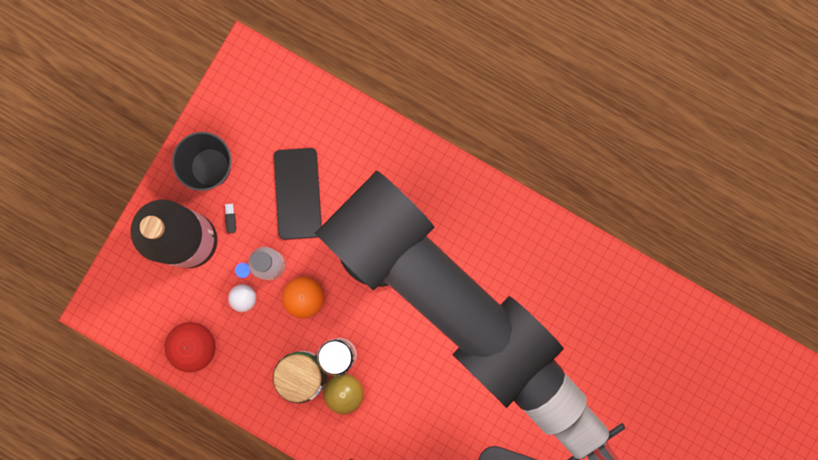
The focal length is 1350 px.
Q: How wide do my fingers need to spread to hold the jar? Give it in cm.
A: 7
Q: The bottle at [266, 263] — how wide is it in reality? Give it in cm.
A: 5
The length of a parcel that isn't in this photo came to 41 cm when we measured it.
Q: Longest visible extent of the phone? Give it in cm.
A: 14
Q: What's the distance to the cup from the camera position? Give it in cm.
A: 211
